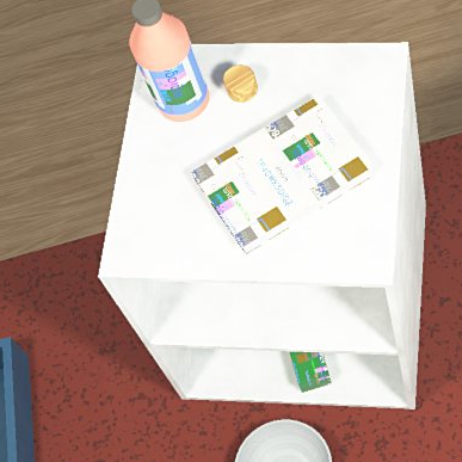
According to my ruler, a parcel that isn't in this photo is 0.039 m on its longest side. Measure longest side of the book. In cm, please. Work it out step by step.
Distance ≈ 136.8 cm
Edges: (219, 213), (348, 133)
Apparent size = √((348 - 219)² + (213 - 133)²) = 152 px
Focal length ≈ 1230 px
Real size = distance × apparent size / focal length = 136.8 × 152 / 1230 = 16.9 cm
